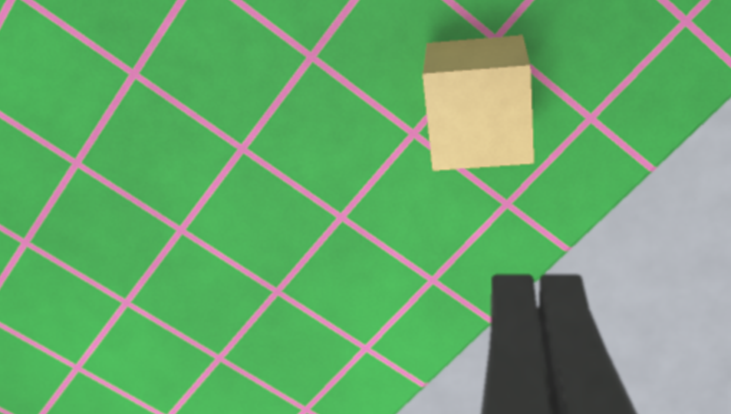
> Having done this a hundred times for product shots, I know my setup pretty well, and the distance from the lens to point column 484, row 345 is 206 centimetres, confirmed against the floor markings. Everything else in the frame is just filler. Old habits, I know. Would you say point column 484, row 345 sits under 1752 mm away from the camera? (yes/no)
no
